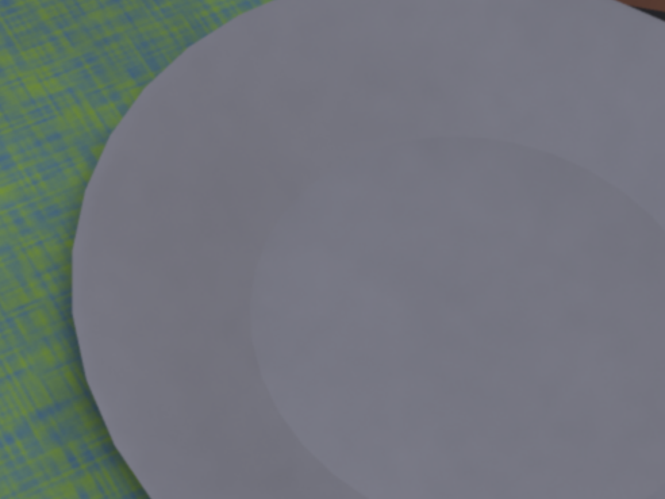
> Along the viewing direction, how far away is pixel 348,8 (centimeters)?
approx. 59.1 centimeters
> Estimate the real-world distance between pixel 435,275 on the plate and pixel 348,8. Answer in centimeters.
approx. 9 centimeters
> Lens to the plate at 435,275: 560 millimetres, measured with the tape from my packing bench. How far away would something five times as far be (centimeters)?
280 centimeters
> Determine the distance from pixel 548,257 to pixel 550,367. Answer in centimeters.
approx. 3.8 centimeters
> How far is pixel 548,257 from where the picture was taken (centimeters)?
approx. 56.9 centimeters
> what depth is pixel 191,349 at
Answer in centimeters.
approx. 52.8 centimeters
